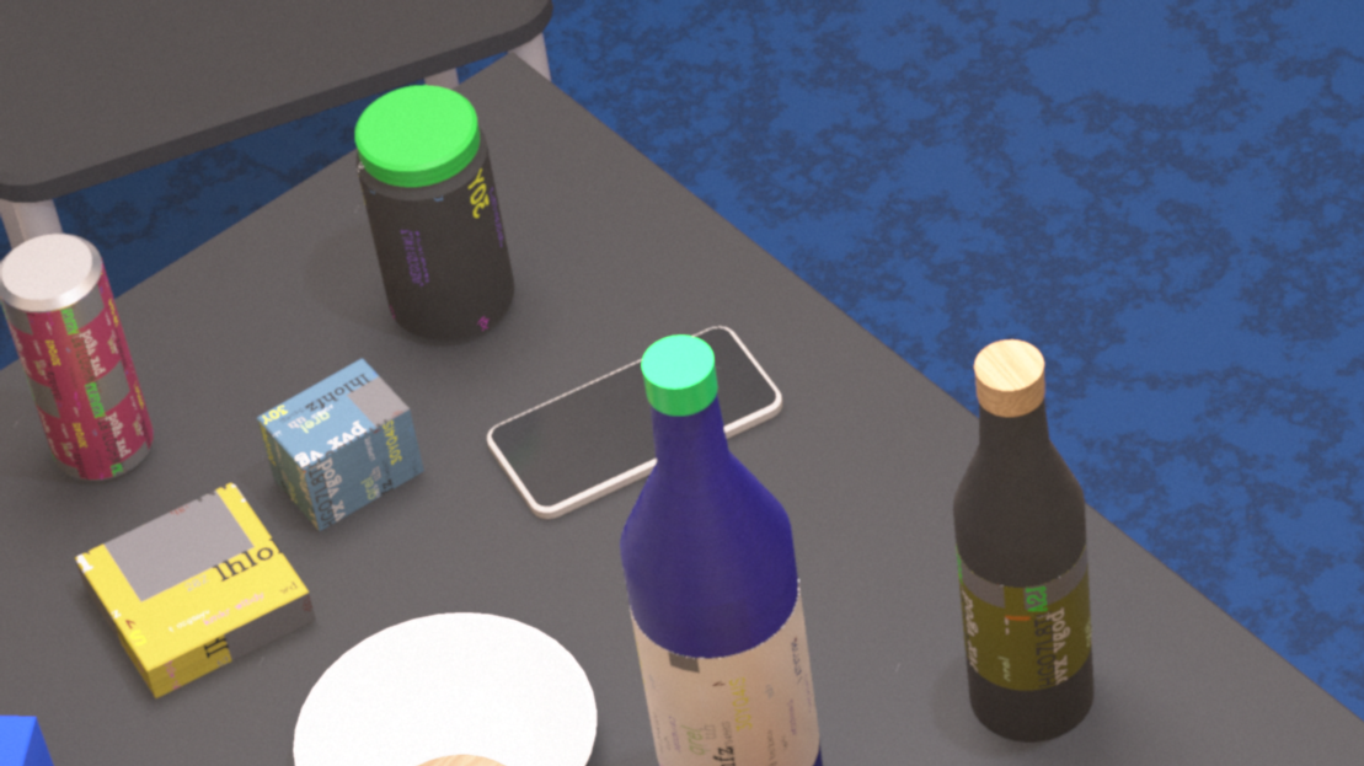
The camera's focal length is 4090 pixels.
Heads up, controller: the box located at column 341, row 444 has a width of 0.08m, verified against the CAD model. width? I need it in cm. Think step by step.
True span ≈ 8.0 cm, as given
There's nothing to calculate: the width is 8.0 cm.
